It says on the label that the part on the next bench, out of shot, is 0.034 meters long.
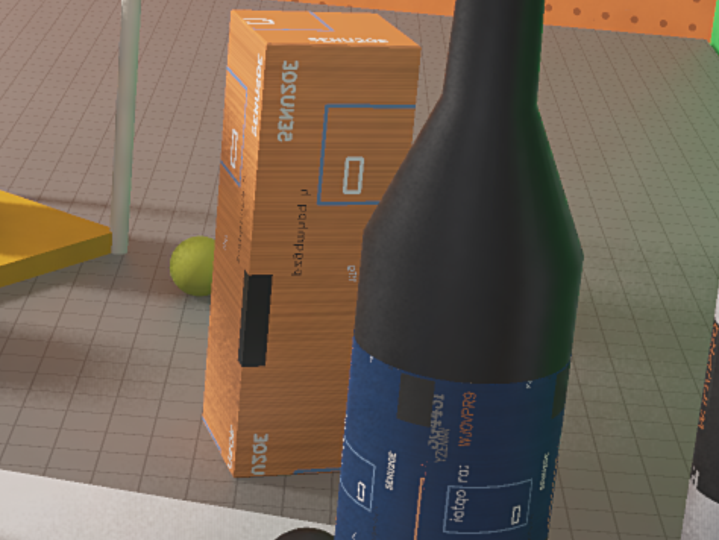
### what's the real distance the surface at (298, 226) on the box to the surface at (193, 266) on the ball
They're about 0.245 meters apart.

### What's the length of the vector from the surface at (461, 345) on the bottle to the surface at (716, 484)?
They're about 0.235 meters apart.

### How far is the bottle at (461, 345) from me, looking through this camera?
Around 0.651 meters.

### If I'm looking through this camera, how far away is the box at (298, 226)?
Approximately 0.885 meters.

